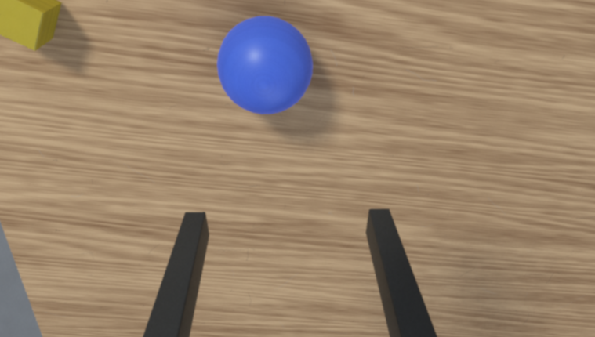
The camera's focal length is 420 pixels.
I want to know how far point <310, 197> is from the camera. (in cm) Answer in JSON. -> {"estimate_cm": 34}
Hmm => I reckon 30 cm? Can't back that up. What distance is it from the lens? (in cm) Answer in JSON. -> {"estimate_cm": 34}
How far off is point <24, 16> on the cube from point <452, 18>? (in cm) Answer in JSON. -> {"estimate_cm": 25}
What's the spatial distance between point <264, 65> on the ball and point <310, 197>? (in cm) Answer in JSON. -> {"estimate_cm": 15}
